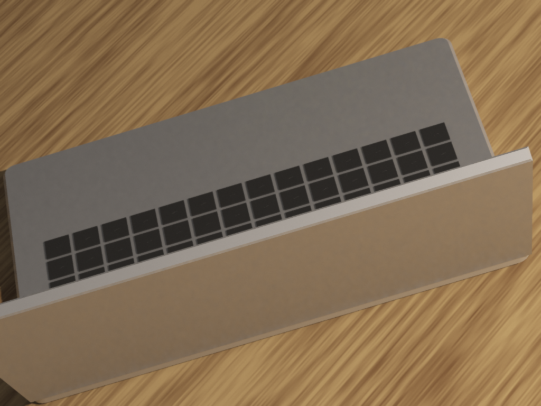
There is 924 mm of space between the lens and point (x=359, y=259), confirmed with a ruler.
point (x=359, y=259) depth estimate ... 924 mm
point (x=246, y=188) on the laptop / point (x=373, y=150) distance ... 67 mm
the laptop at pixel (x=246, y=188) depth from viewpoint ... 1071 mm
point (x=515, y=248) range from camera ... 981 mm
